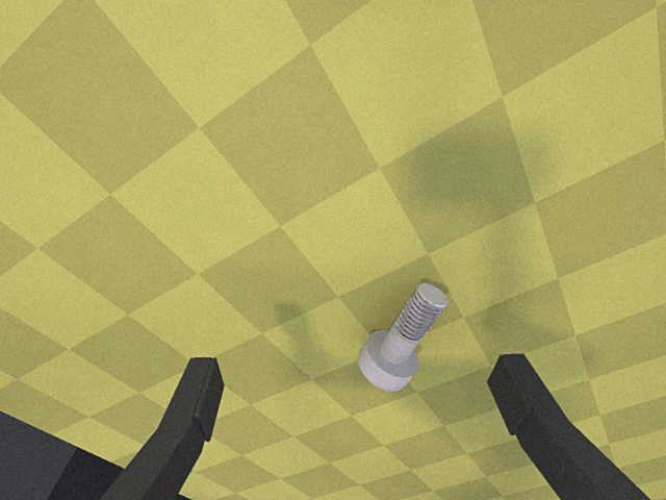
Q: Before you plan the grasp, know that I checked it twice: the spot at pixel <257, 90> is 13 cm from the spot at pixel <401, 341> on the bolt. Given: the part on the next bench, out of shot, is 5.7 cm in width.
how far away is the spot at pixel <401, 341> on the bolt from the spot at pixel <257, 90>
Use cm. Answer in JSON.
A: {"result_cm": 13}
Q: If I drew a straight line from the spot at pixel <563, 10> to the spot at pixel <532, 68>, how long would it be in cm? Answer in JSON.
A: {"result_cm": 1.8}
